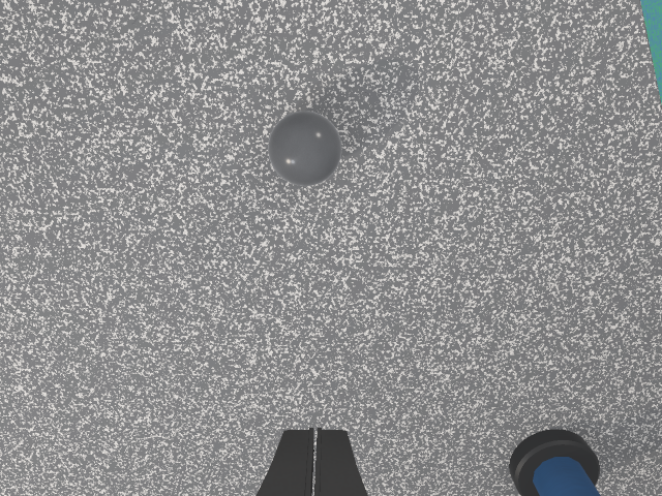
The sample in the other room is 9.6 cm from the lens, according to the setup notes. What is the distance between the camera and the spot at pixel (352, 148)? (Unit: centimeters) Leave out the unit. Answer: 42.5
